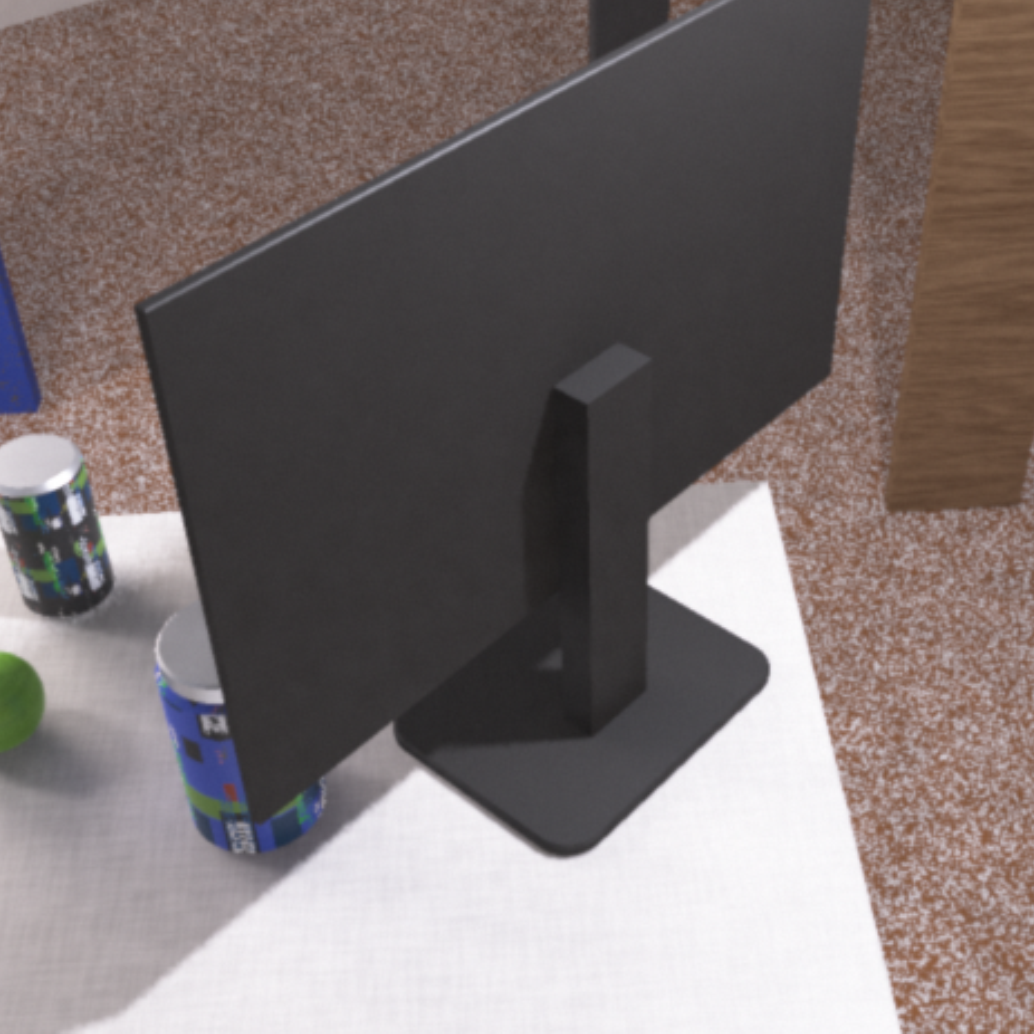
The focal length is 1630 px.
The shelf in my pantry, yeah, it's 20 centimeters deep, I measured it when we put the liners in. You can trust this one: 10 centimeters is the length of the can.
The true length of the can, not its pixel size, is 10 centimeters.
